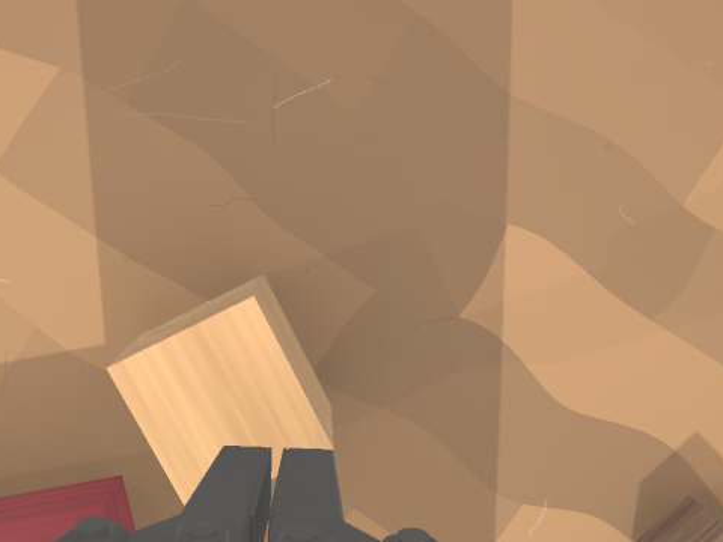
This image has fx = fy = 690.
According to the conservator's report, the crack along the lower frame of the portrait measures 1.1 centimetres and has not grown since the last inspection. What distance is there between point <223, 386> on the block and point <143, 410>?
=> approx 1.8 centimetres
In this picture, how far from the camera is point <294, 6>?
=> Approximately 16 centimetres.
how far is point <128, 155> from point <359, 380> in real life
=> Around 7.9 centimetres, point to point.
